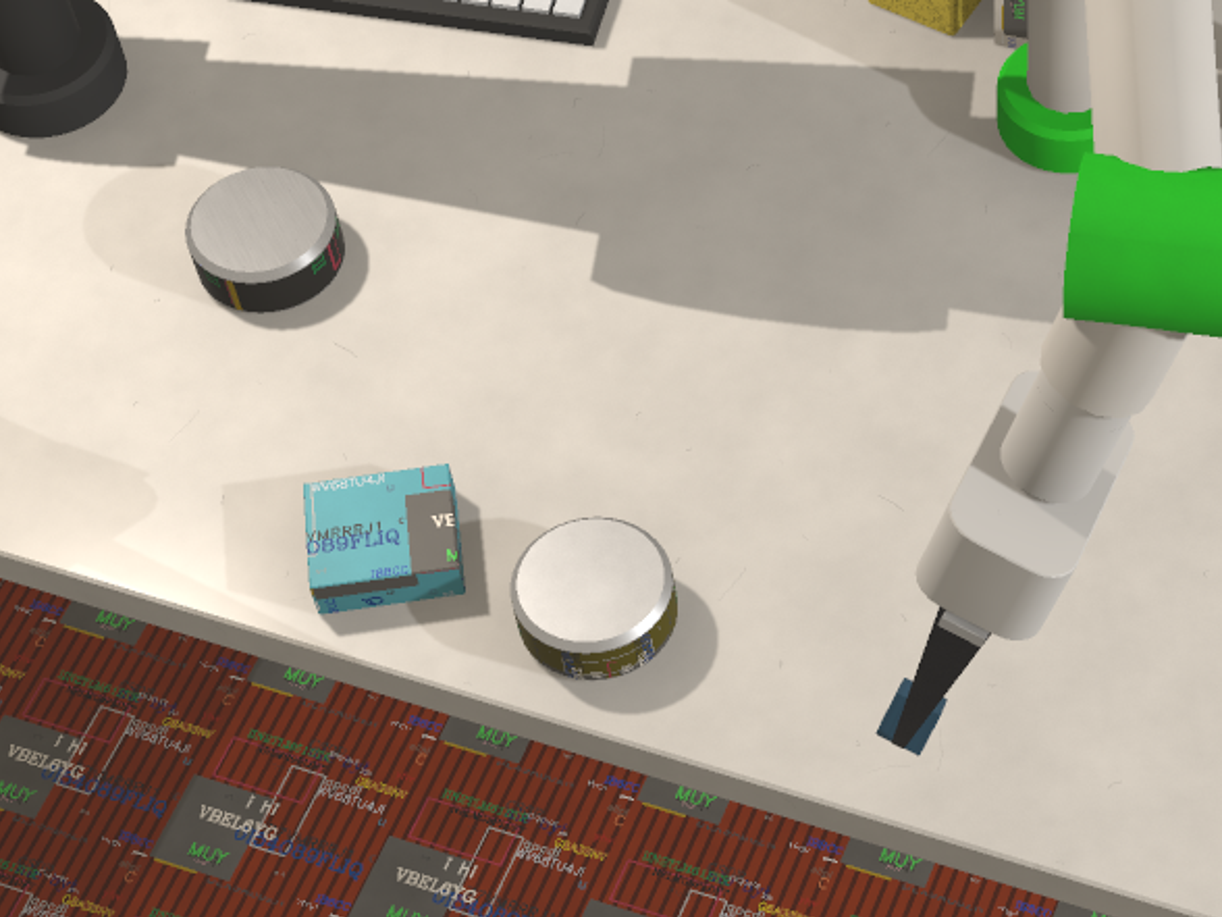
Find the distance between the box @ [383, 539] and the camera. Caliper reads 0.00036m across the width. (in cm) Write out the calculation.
0.00036m can't be right, so I'll go by the picture.
Physical size ~ 8.0 cm
Edges: (308, 549), (459, 528)
Size in pixels = sqrt((459 - 308)**2 + (549 - 528)**2) = 152 px
Focal length ~ 2920 px
Distance = focal length * physical size / size in pixels = 2920 * 8.0 / 152 = 153.7 cm
